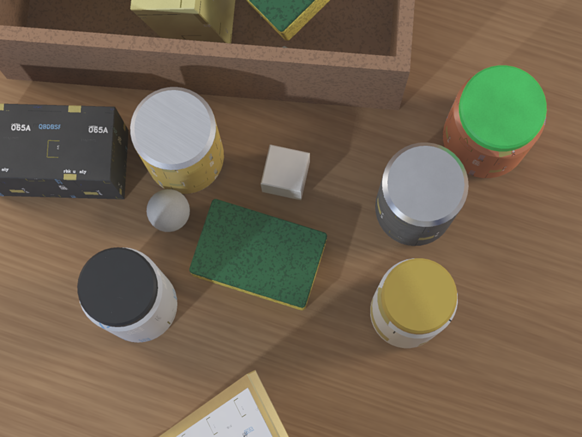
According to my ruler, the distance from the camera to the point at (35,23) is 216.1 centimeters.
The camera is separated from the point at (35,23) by 216.1 centimeters.
